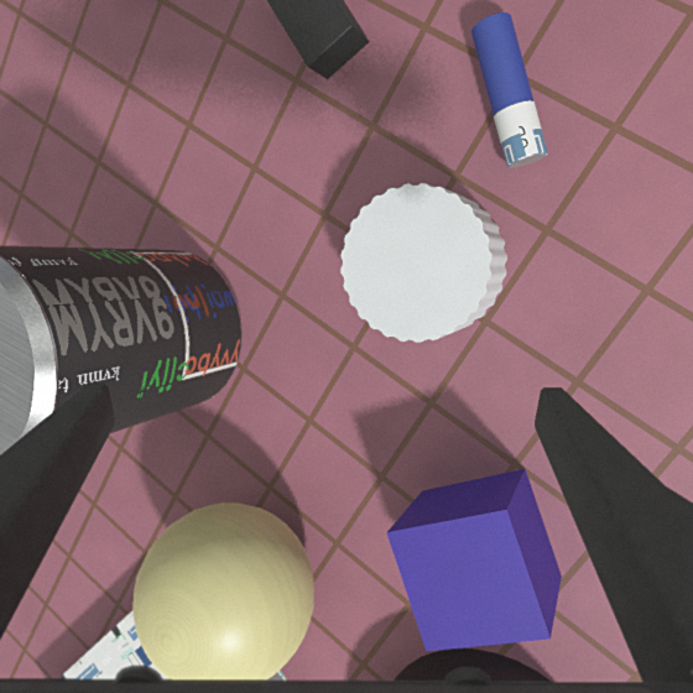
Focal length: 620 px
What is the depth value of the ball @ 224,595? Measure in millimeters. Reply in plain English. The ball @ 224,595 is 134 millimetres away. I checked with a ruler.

The depth at the ball @ 224,595 is 134 millimetres.

